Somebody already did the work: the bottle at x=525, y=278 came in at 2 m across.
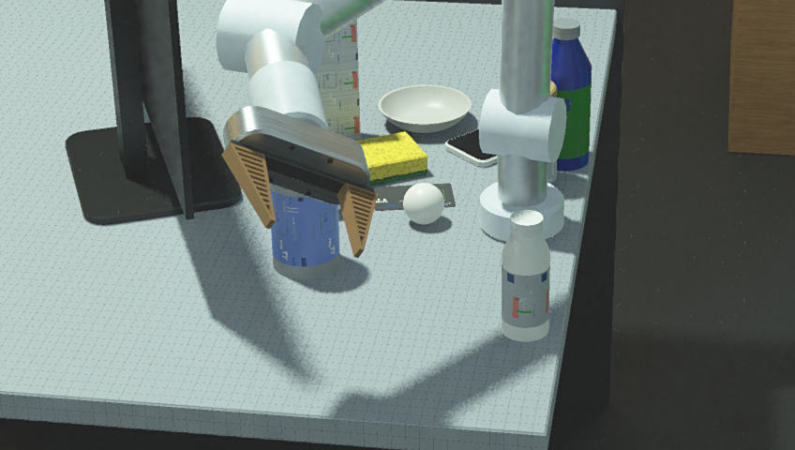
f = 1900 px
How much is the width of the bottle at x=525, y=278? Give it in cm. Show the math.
2 m can't be right, so I'll go by the picture.
Distance from the camera ≈ 174.4 cm
Edge pixels: (502, 275), (549, 275)
Span in the image = 549 − 502 = 47 px
True span = distance from the camera × span in the image ÷ focal length = 174.4 × 47 ÷ 1900 = 4.3 cm
